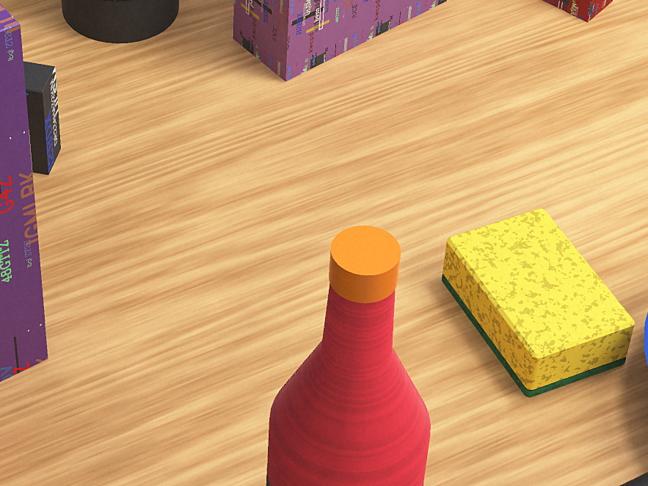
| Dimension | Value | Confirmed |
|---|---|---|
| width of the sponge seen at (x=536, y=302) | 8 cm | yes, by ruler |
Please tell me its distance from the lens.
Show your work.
True span = 8.0 cm (from the question)
Edges: (483, 339), (587, 263)
Apparent span = √((587 - 483)² + (339 - 263)²) = 129 px
Focal length ≈ 1850 px
Depth = focal length × true span / apparent span = 1850 × 8.0 / 129 = 114.7 cm
